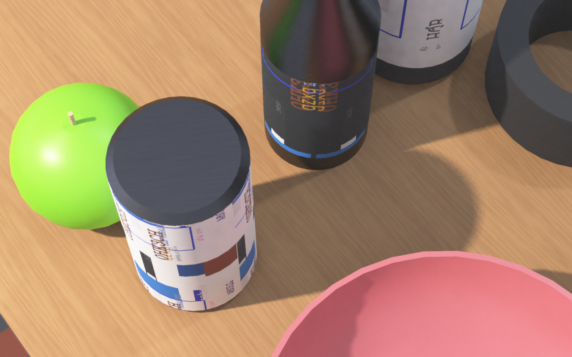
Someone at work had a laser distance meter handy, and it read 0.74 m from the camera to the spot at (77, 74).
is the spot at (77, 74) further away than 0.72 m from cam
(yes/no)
Yes
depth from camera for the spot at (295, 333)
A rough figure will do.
0.61 m from the camera.
